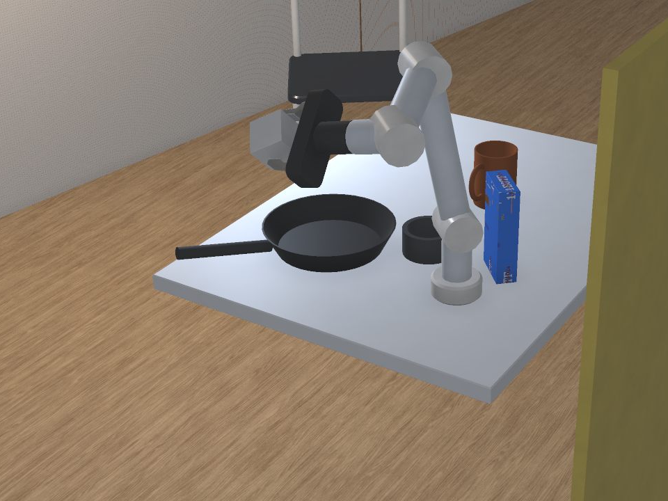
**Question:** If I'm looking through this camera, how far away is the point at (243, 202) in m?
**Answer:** Roughly 4.4 meters.

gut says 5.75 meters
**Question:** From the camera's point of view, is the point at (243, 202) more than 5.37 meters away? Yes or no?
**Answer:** No.

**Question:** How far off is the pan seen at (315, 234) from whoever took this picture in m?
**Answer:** Roughly 2.23 meters.

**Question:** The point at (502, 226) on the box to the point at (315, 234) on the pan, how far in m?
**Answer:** Roughly 0.38 meters.

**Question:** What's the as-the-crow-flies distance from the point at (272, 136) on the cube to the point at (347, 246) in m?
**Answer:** Roughly 0.43 meters.

